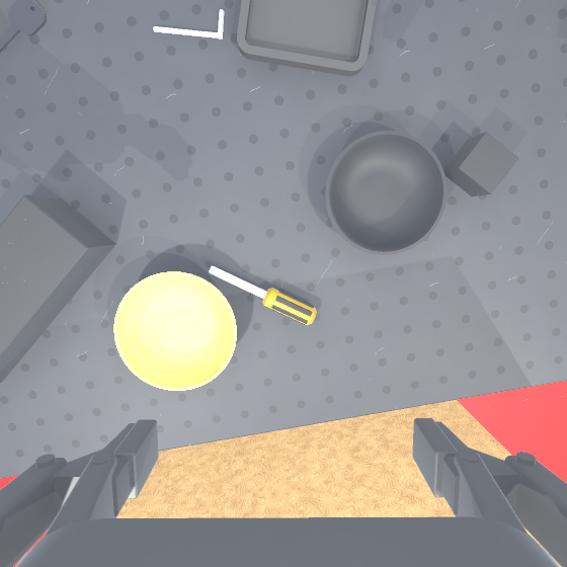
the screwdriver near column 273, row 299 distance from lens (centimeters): 39
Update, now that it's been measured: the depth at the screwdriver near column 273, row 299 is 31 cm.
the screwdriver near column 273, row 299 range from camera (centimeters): 31
